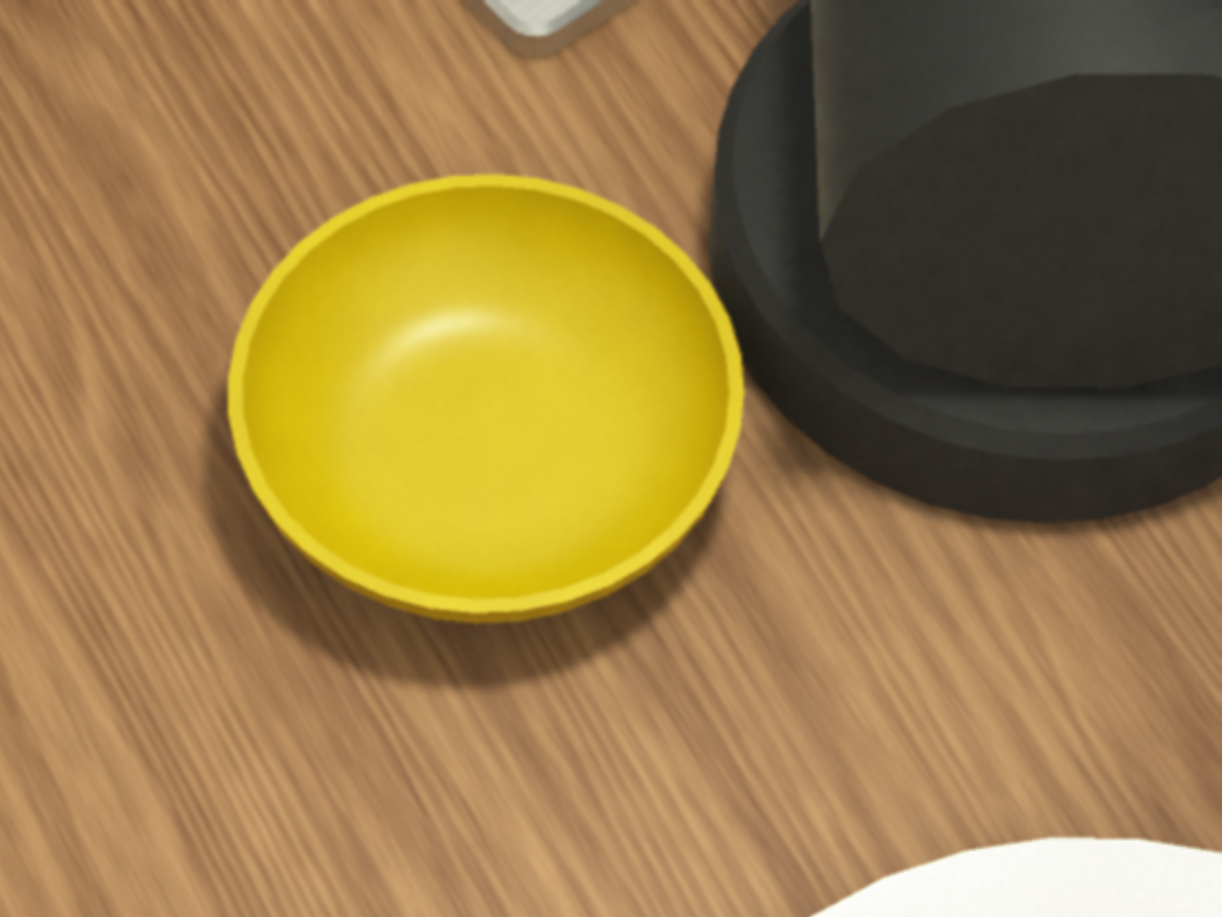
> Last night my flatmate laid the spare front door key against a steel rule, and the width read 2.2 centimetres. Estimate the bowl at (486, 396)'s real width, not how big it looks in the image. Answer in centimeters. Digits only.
10.9
